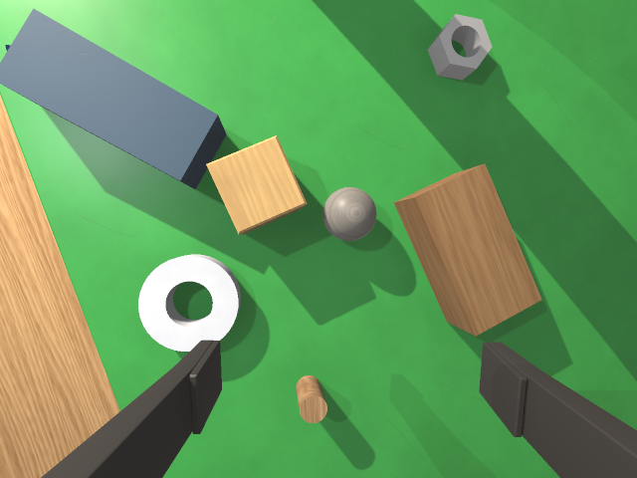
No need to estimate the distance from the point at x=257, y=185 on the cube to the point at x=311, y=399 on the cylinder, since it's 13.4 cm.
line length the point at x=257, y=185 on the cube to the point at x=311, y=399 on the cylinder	13.4 cm
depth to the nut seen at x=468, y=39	24.7 cm
